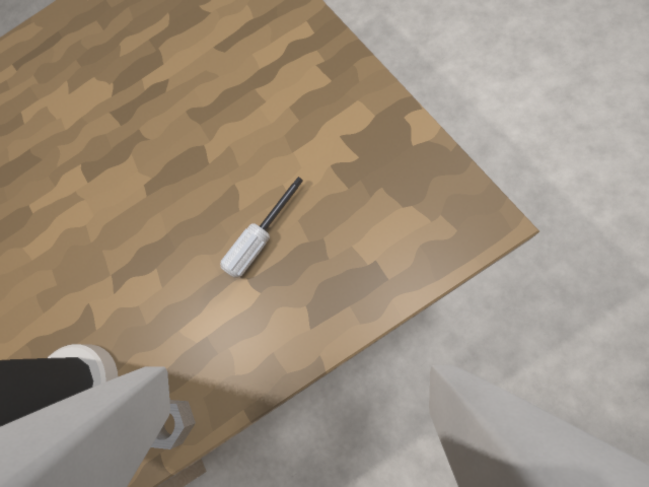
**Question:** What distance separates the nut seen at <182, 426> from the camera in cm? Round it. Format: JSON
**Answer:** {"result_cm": 33}

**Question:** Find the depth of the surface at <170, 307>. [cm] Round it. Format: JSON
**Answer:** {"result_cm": 39}

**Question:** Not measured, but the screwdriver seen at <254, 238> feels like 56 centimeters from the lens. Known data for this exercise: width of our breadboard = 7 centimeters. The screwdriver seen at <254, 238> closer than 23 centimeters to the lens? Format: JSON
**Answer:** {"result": false}

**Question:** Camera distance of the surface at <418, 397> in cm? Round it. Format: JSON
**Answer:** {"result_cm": 90}

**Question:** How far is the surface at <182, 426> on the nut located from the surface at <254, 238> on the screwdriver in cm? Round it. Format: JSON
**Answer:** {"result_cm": 19}

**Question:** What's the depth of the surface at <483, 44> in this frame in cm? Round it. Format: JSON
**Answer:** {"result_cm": 116}

